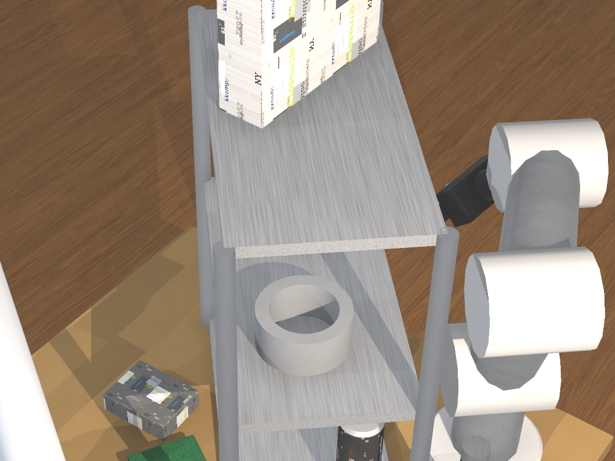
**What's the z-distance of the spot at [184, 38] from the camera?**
3.52 meters.

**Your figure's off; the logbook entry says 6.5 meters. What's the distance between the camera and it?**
6.5 meters.

